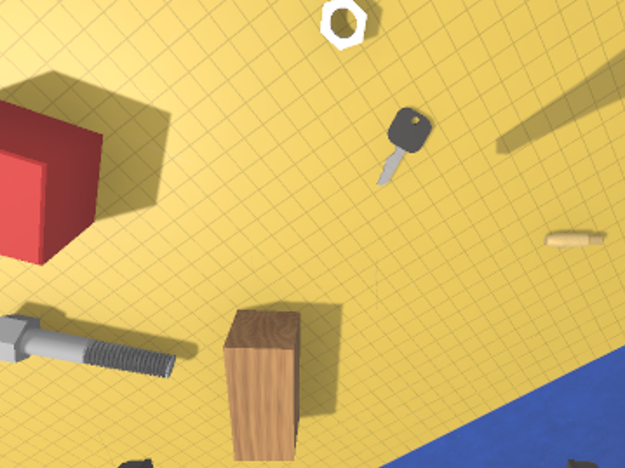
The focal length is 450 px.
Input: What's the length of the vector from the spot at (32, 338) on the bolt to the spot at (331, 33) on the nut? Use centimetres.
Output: around 24.3cm
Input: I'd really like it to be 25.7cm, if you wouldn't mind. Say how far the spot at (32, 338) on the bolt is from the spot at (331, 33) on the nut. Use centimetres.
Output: around 24.3cm
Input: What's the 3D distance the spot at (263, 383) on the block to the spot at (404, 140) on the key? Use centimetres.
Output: around 16.4cm
